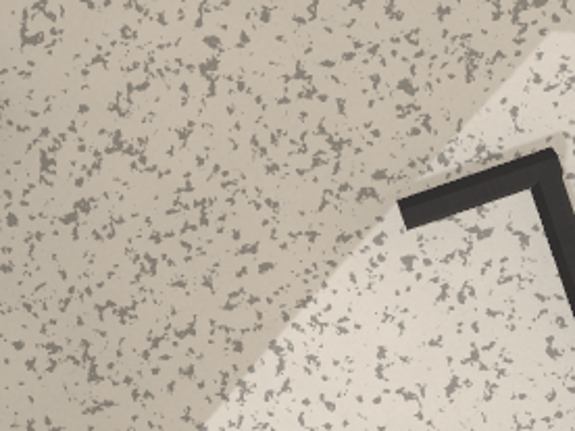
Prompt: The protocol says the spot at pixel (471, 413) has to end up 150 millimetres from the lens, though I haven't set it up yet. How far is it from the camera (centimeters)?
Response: 21.2 centimeters.

